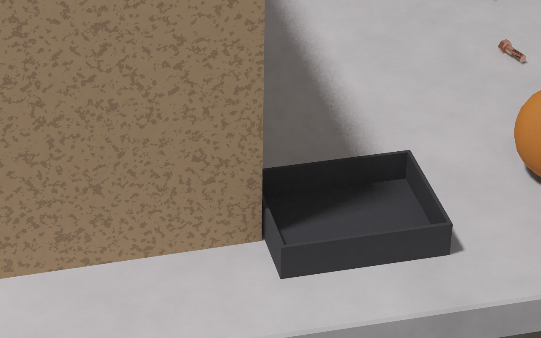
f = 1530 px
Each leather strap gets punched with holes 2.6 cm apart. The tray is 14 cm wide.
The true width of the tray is 14 cm.
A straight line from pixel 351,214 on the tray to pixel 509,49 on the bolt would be 30.4 cm long.
